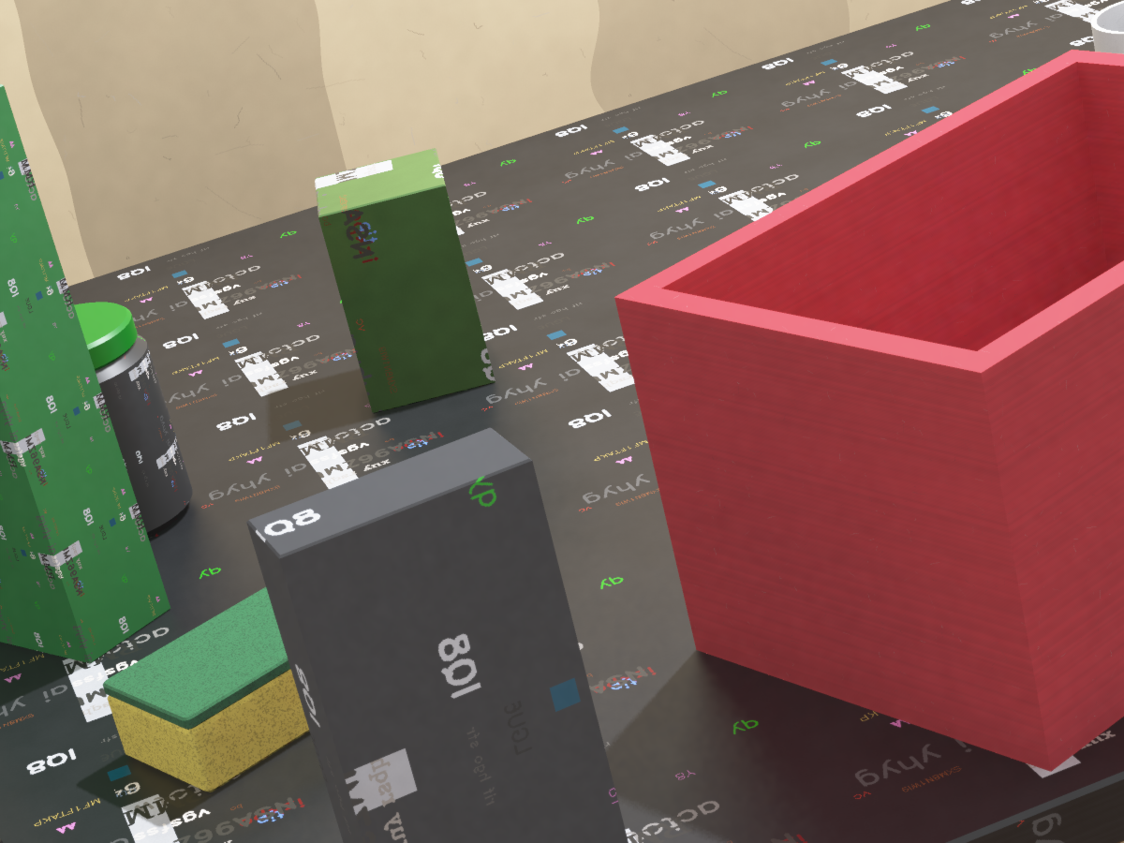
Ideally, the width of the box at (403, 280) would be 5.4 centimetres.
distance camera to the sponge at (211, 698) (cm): 115.5
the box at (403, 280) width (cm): 7.1
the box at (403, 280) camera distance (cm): 148.1
